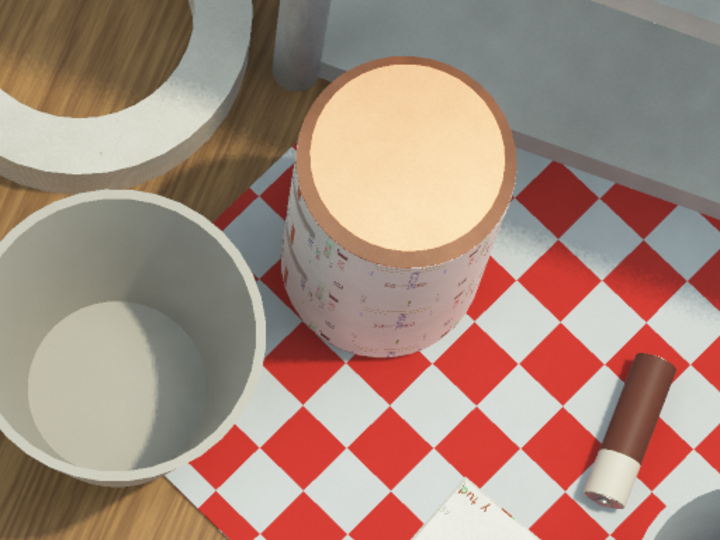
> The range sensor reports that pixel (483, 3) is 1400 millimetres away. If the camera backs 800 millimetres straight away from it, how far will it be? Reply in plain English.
That would be 2200 millimetres.
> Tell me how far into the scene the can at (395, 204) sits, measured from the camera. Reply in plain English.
It's 1241 millimetres away.
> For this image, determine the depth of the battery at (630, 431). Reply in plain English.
It's 1360 millimetres away.
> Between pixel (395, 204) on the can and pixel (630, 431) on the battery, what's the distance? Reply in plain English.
Straight line: 175 millimetres.
